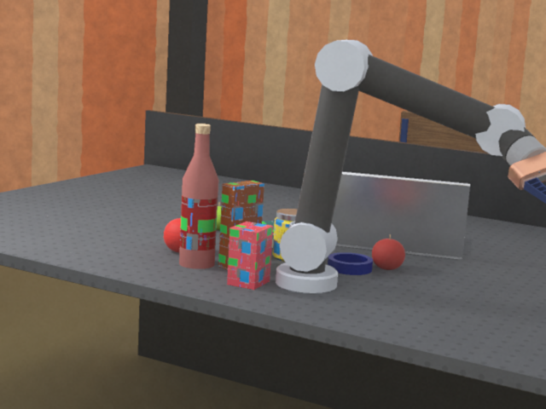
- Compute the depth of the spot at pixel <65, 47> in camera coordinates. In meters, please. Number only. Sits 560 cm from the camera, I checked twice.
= 5.6
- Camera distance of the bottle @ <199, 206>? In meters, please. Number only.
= 2.23
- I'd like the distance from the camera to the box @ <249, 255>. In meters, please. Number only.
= 2.11
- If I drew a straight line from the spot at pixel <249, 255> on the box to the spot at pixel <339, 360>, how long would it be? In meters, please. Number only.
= 1.36
